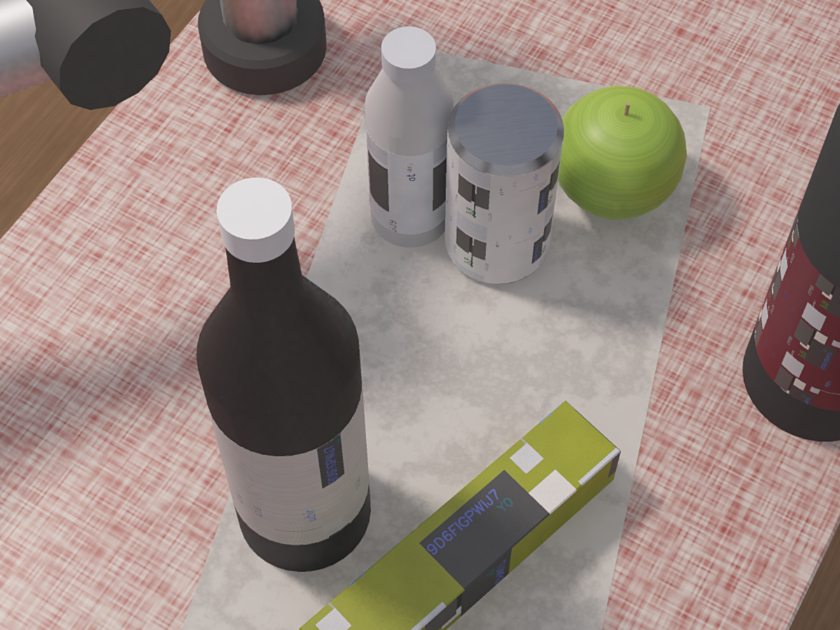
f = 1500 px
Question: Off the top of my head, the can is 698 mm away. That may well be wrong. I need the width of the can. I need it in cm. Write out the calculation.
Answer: Depth ~ 87.1 cm
Opposite edges: (446, 182), (556, 185)
Apparent size = sqrt((556 - 446)**2 + (185 - 182)**2) = 110 px
Real size = depth * apparent size / focal length = 87.1 * 110 / 1500 = 6.4 cm
